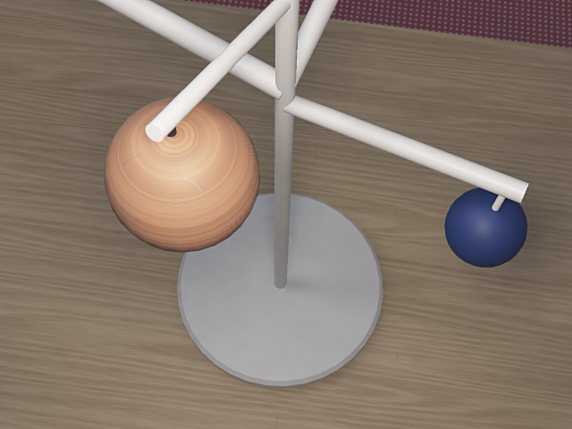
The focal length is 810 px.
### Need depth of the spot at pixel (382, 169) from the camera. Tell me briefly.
67.4 cm.

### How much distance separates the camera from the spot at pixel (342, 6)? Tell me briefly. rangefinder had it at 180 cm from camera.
Based on your figure, 180 cm.

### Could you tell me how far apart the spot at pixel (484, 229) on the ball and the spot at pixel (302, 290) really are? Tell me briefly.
25.1 cm

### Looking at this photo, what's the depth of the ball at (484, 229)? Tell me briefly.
The camera is 37.6 cm from the ball at (484, 229).

